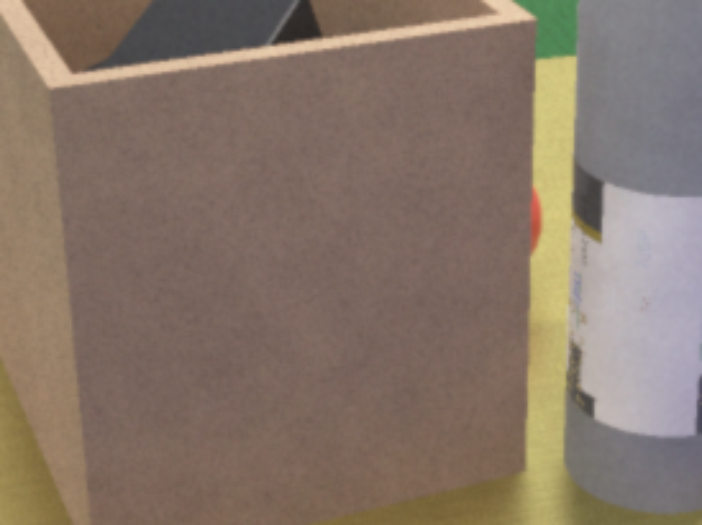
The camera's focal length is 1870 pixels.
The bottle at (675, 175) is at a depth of 75.1 cm.
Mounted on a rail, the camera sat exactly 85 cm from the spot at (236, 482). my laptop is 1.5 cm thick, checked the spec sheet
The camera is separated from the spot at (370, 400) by 85.7 cm.
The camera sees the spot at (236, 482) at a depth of 85 cm.
